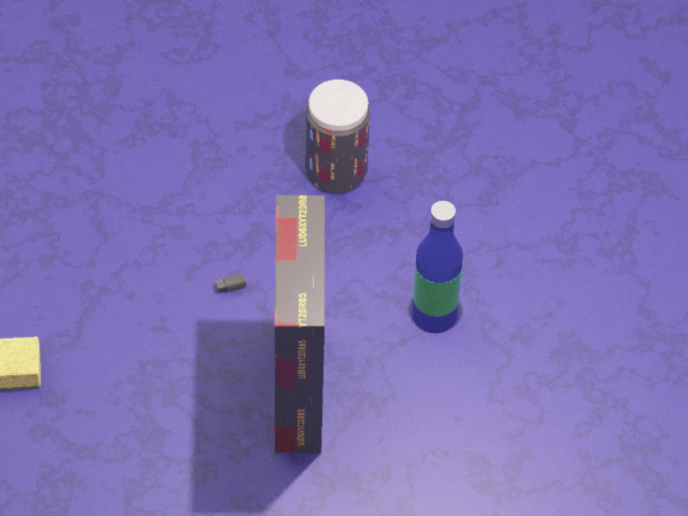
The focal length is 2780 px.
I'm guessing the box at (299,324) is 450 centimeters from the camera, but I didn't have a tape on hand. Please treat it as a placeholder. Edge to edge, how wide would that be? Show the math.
Distance ≈ 331.1 cm
Edge pixels: (274, 324), (324, 324)
Size in pixels = 324 - 274 = 50 px
Real size = distance · size in pixels / focal length = 331.1 · 50 / 2780 = 6.0 cm
